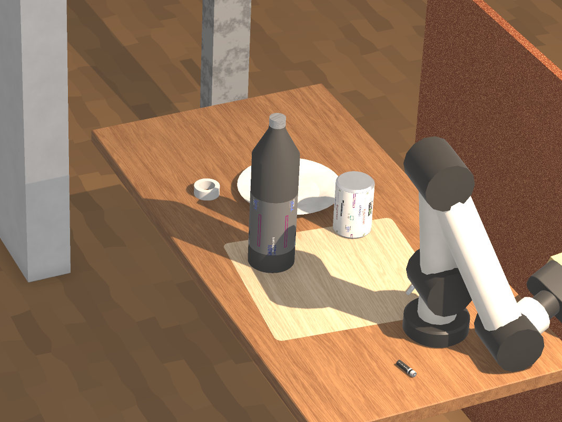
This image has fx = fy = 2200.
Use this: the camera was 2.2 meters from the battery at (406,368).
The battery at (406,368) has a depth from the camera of 2.2 meters.
